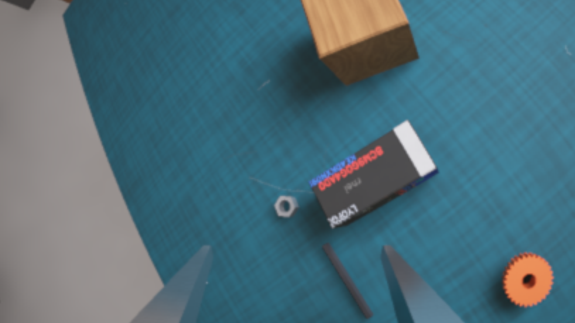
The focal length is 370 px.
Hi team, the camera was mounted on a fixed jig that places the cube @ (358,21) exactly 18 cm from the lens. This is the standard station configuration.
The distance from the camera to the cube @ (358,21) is 18 cm.
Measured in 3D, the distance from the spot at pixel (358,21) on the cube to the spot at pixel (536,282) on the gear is 16.9 cm.
